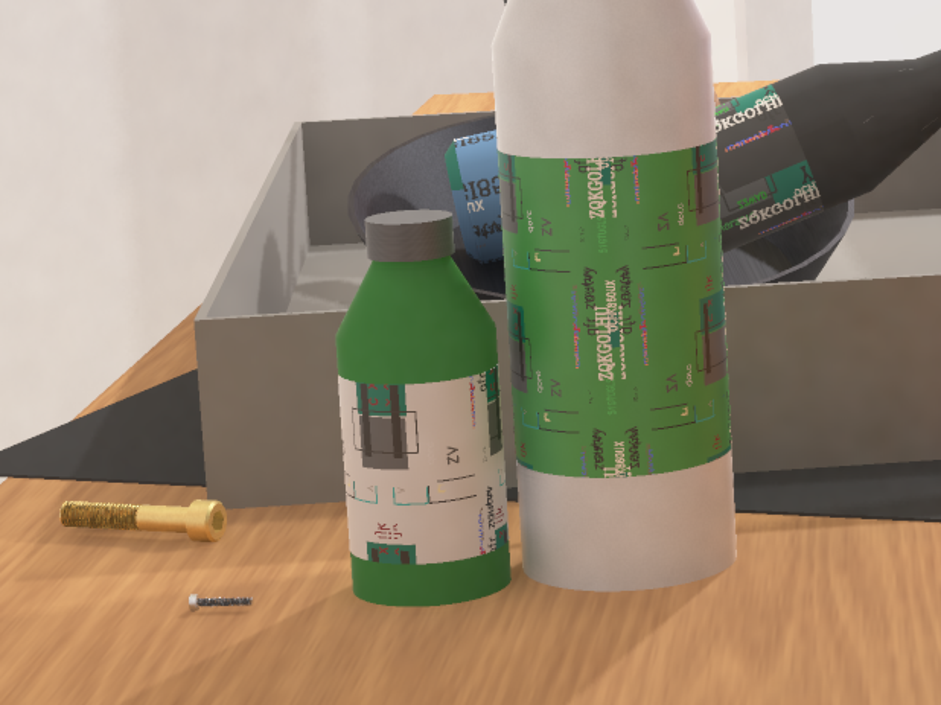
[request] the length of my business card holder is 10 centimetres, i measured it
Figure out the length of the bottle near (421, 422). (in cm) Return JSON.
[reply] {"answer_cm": 13.5}
